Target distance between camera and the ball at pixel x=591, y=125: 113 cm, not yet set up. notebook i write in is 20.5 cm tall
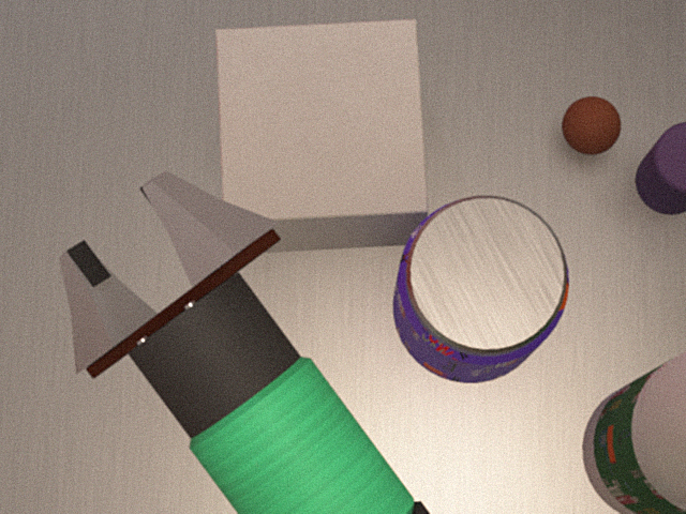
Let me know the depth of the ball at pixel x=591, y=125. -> 85.7 cm.
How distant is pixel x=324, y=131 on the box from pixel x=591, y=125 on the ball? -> 15.5 cm.
